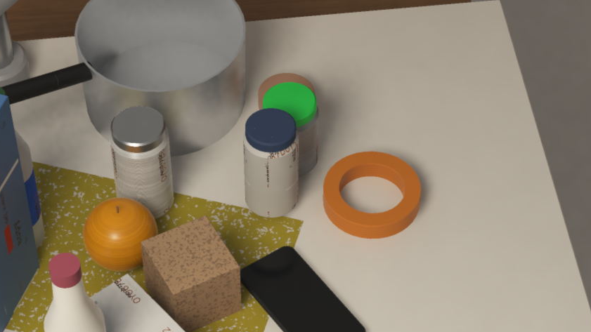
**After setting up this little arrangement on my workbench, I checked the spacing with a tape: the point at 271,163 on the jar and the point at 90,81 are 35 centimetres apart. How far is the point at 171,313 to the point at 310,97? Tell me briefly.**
It comes to 42 centimetres.

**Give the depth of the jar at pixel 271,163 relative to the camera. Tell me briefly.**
259 centimetres.

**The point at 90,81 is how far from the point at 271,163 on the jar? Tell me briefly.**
I get 35 centimetres.

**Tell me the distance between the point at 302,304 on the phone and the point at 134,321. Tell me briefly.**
I get 28 centimetres.

